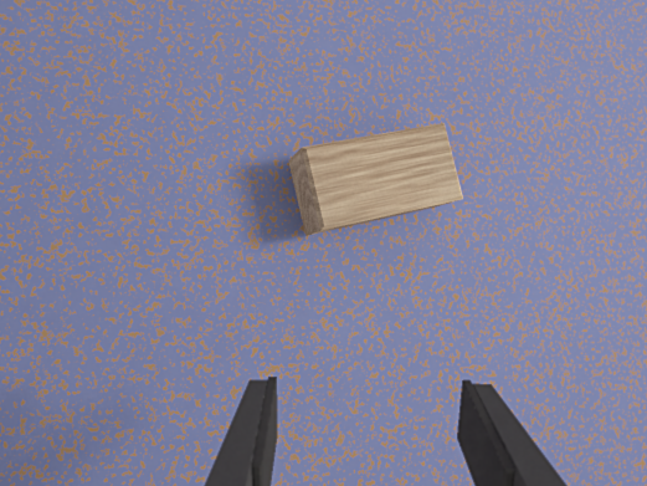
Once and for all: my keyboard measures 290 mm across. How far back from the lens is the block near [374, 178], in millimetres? 186
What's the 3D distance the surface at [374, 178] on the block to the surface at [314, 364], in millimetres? 76
